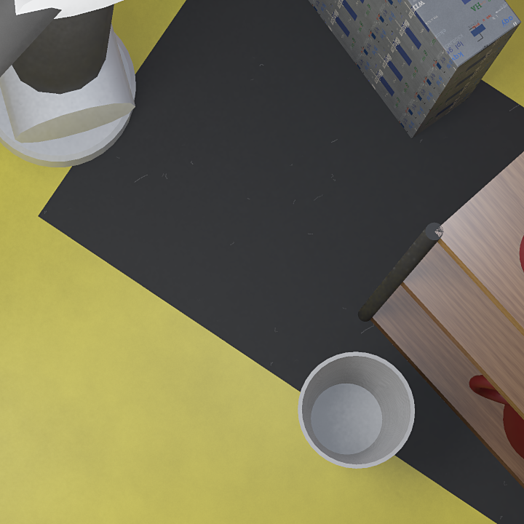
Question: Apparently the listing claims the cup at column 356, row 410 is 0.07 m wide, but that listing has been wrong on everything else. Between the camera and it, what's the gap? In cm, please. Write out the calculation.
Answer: Physical size ~ 8.7 cm
Opposite edges: (315, 368), (397, 451)
Size in the image = sqrt((397 - 315)**2 + (451 - 368)**2) = 117 px
Focal length ~ 2940 px
Distance from the camera = focal length * physical size / size in the image = 2940 * 8.7 / 117 = 218.6 cm
